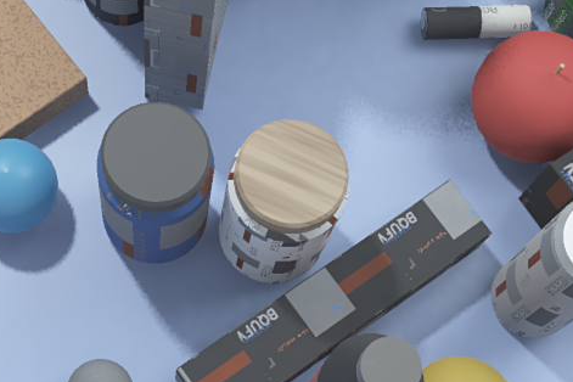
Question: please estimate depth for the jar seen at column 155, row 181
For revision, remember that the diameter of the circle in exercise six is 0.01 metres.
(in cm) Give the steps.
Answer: Real size ≈ 6.2 cm
Endpoints: (99, 183), (212, 183)
Size in pixels = 212 - 99 = 113 px
Focal length ≈ 1240 px
Depth = focal length × real size / size in pixels = 1240 × 6.2 / 113 = 68.0 cm
